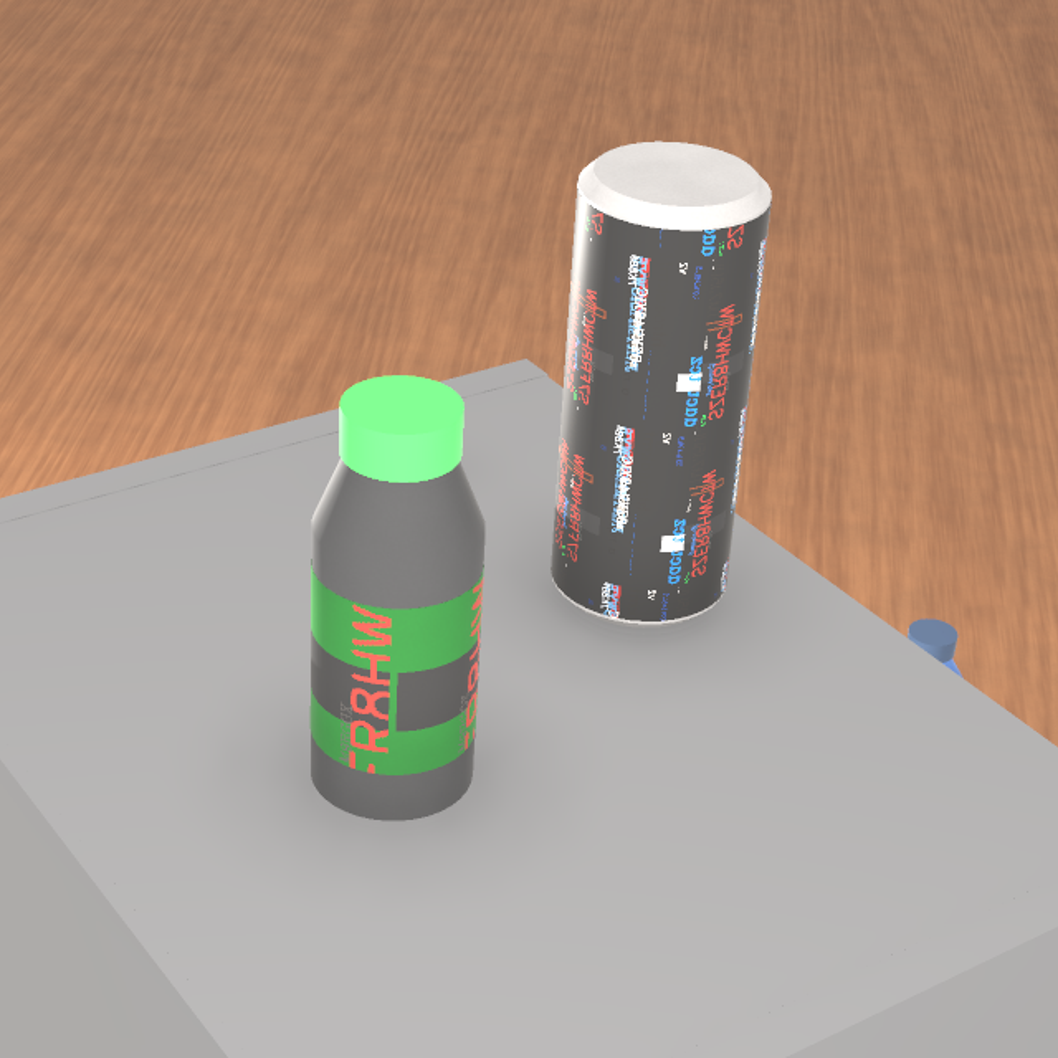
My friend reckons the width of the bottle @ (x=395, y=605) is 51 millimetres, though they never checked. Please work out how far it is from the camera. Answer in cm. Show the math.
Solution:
True size: about 4.2 cm
Edge pixels: (311, 598), (481, 598)
Size in pixels = 481 - 311 = 170 px
Focal length: about 2300 px
Distance from the camera = focal length * true size / size in pixels = 2300 * 4.2 / 170 = 56.8 cm
